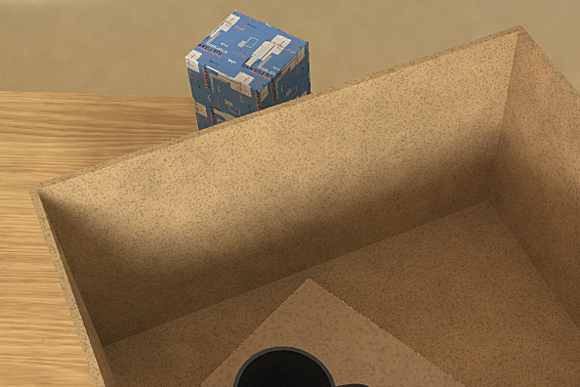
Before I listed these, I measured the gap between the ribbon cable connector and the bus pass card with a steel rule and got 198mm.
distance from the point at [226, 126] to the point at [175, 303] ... 205mm
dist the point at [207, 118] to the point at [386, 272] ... 215mm
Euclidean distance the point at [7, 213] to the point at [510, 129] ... 489mm
